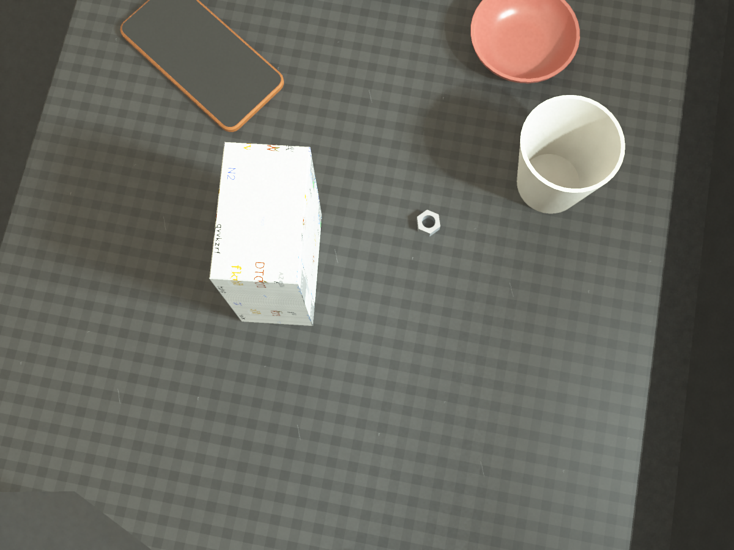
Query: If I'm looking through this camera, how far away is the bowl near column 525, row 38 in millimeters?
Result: 825 mm.
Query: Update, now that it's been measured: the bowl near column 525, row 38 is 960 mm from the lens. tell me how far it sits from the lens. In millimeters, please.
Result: 960 mm.
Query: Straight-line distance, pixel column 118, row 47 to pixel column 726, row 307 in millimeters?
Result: 1063 mm.
